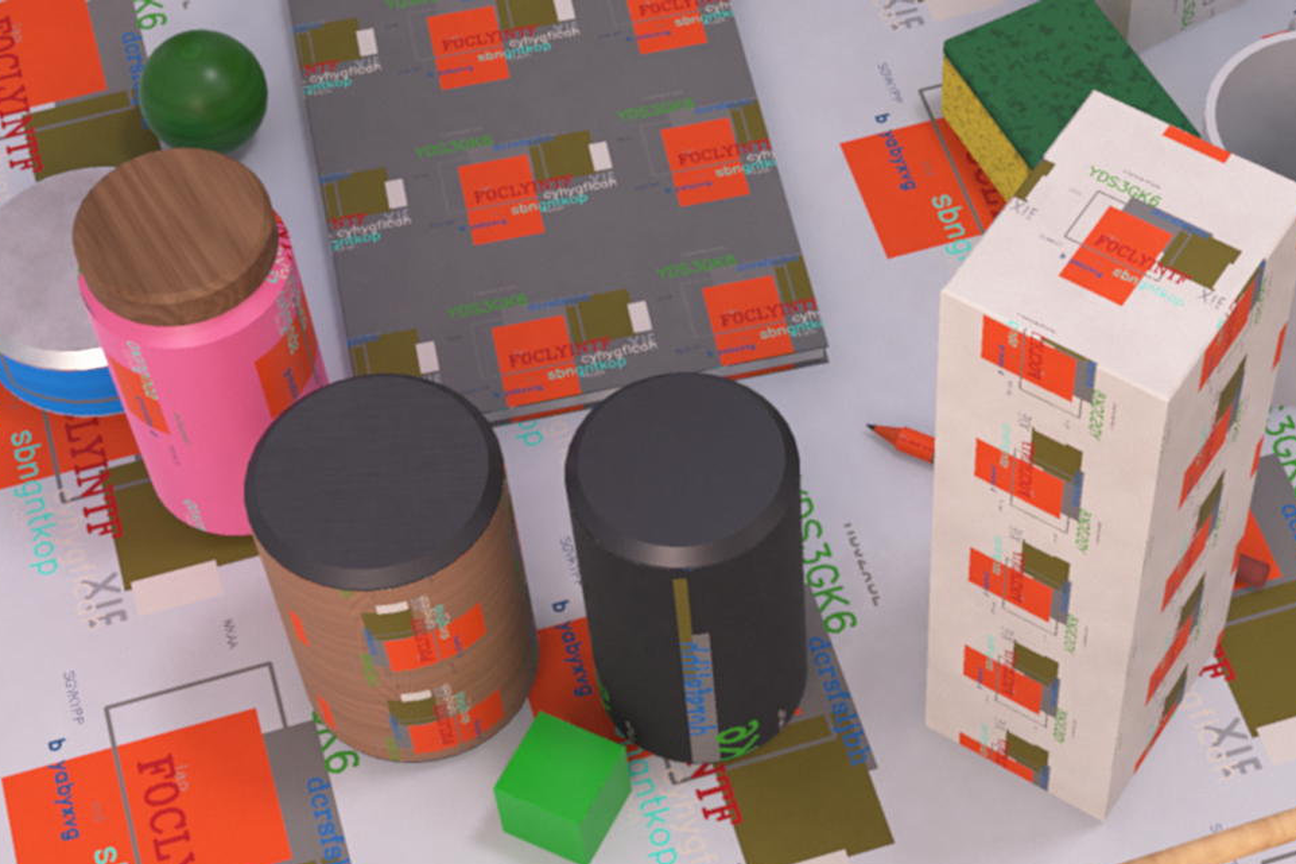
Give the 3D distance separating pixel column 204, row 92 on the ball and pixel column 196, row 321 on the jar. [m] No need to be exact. about 0.18m
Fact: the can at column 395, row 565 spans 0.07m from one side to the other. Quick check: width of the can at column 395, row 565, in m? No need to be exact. 0.07m
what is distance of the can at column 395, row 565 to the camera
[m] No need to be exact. about 0.76m
